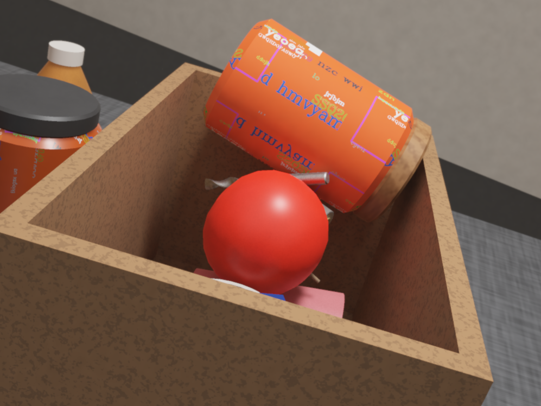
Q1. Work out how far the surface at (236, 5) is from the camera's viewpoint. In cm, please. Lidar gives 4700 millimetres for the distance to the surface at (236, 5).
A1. 470 centimeters.

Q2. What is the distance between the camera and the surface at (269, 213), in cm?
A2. The camera is 53.4 centimeters from the surface at (269, 213).

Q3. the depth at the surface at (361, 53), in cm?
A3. Depth: 439.5 centimeters.

